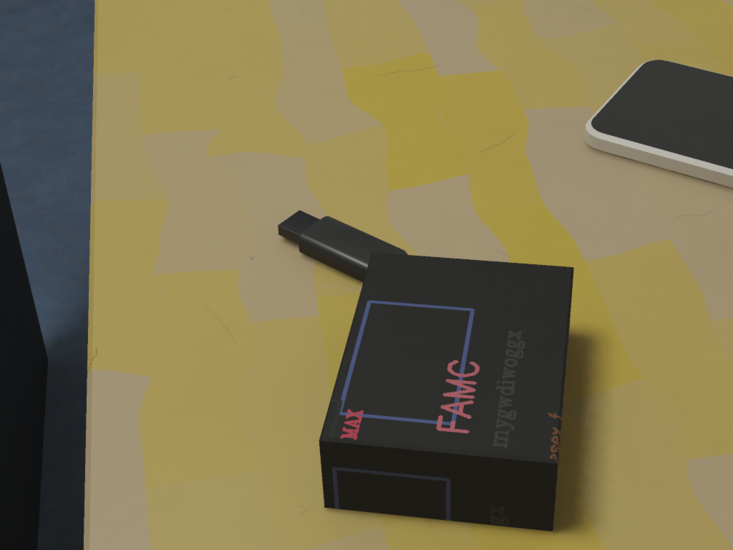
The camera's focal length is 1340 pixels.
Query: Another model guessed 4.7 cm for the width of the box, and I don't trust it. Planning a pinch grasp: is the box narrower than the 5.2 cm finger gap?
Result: No.
